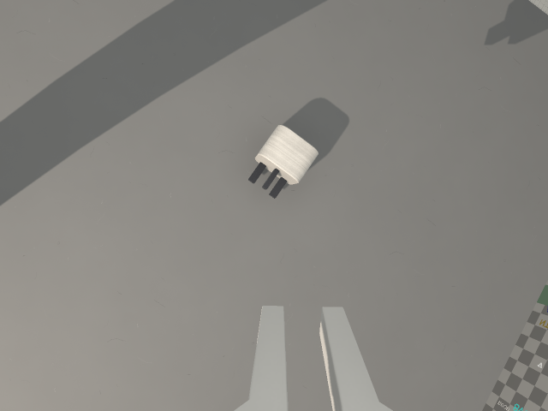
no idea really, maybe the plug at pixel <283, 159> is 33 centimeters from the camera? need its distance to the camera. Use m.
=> About 0.278 m
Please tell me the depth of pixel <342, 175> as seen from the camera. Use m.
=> About 0.332 m
